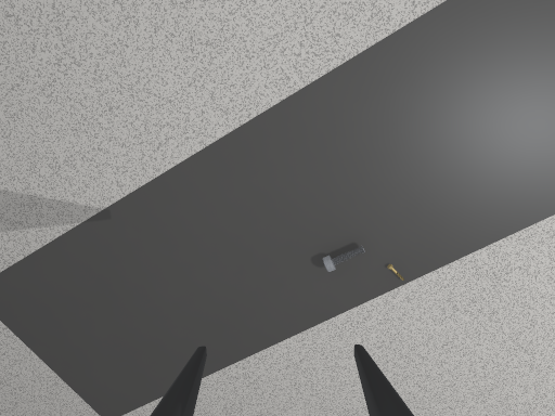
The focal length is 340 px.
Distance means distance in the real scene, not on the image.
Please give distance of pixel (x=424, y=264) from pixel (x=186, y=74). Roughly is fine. 11 inches
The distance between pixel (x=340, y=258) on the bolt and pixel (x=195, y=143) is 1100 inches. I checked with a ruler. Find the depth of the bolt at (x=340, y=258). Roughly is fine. 13 inches
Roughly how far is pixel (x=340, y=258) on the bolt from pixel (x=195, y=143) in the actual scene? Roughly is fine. I think there's been a mix-up: it looks like 7 inches, not 1100 inches.
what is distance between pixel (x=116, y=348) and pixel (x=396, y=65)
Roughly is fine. 16 inches
